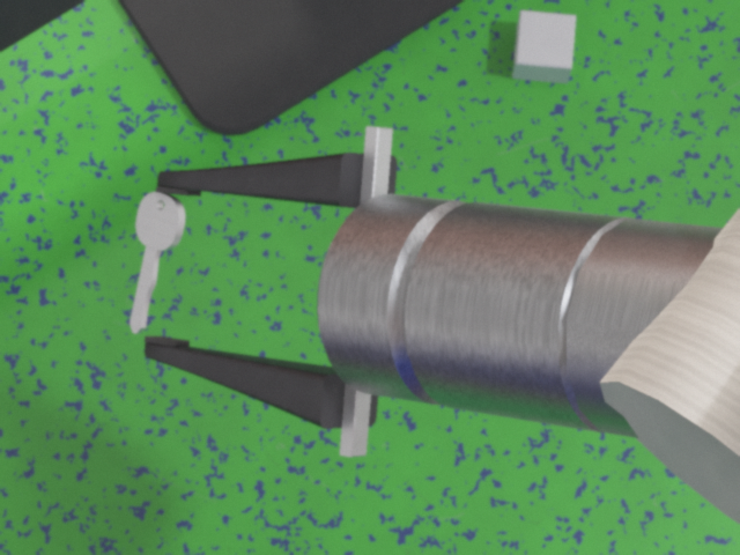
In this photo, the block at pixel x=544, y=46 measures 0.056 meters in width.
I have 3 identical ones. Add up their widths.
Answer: 0.168 meters
